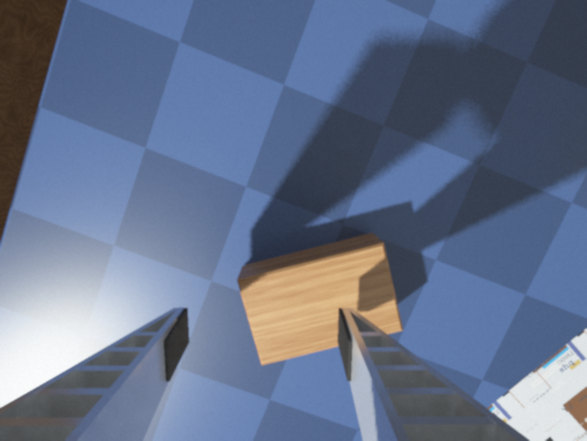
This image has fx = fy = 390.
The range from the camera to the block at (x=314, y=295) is 7 inches.
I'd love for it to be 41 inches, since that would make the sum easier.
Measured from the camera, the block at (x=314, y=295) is 7 inches away.
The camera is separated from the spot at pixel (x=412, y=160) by 8 inches.
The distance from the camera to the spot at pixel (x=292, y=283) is 7 inches.
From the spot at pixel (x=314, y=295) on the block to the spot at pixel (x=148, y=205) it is 4 inches.
